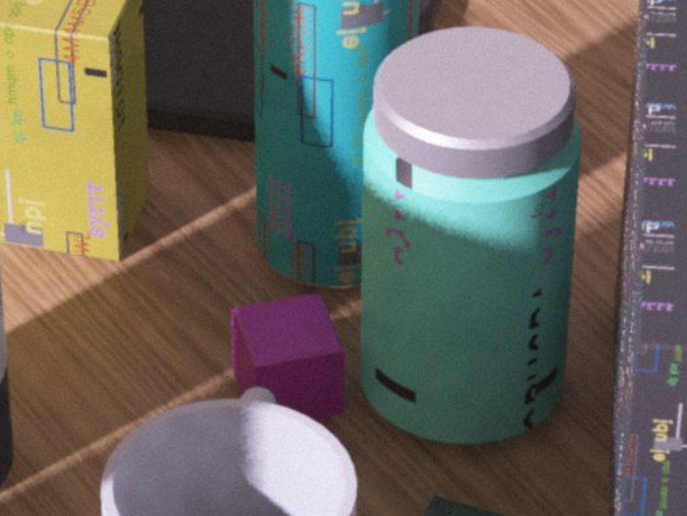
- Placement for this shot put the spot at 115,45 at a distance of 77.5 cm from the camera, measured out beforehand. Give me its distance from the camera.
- 77.5 cm
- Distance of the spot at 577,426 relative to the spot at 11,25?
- 16.3 cm
